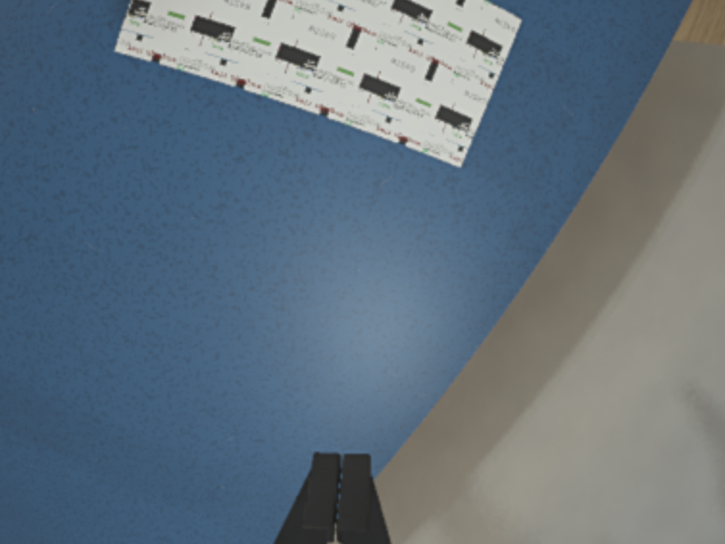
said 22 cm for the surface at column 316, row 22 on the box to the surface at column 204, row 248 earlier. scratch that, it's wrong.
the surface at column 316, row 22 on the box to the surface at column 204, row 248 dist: 18 cm.
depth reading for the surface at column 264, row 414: 41.9 cm.
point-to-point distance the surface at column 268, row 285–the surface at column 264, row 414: 13.1 cm.
